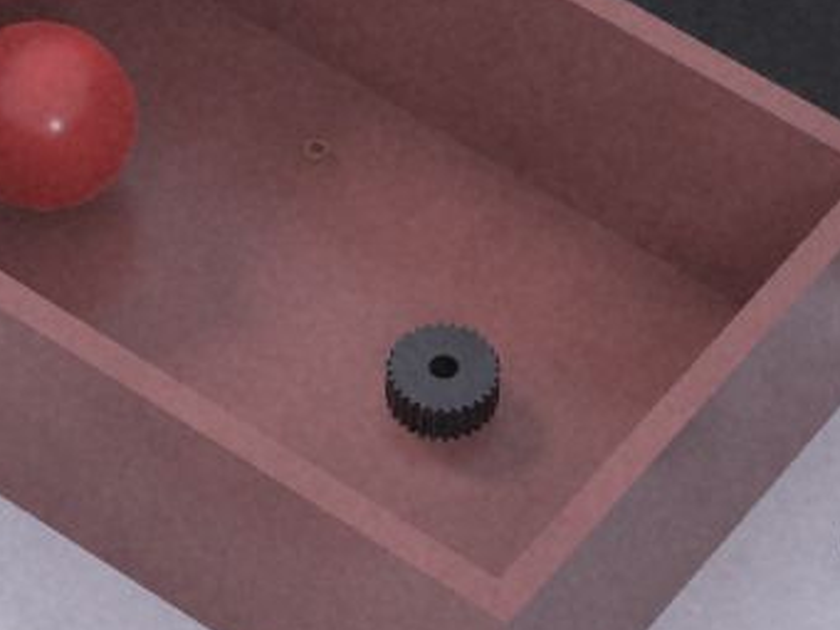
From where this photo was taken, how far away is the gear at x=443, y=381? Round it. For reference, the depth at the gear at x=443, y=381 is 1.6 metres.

1.6 metres

